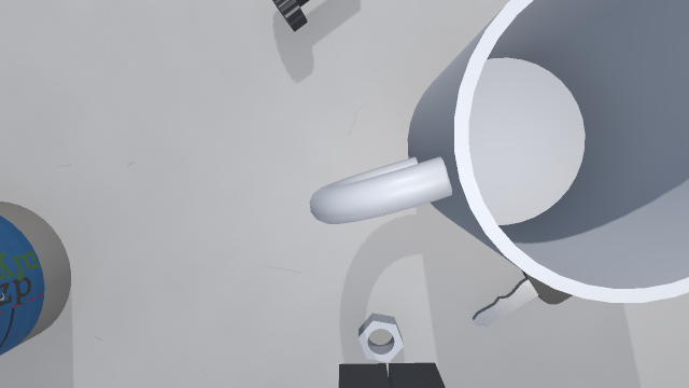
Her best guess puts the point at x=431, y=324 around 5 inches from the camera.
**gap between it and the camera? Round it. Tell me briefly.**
I'd say 7 inches.

